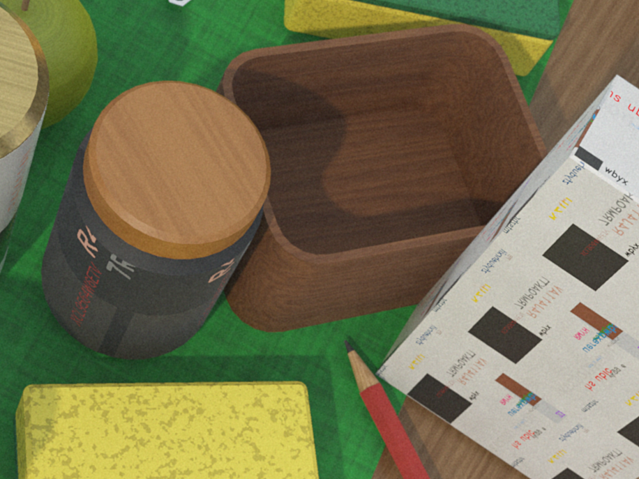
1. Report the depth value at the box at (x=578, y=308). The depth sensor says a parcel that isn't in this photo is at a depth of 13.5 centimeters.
49.5 centimeters.
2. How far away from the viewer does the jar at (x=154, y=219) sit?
48 centimeters.
